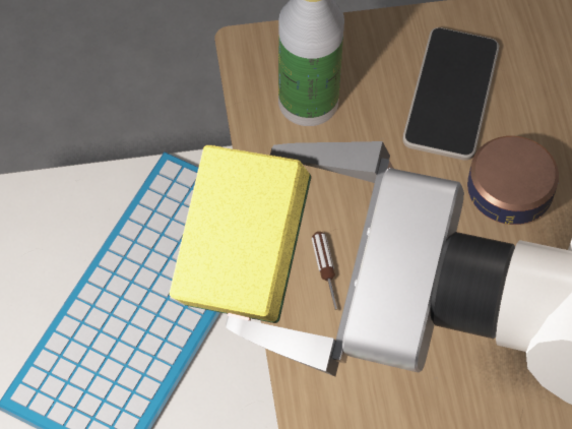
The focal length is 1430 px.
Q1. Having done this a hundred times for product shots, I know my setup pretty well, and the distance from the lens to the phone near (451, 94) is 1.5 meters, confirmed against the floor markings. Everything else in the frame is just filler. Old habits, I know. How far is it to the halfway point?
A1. 0.75 meters.

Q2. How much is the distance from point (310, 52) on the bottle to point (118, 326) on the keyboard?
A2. Roughly 0.319 meters.

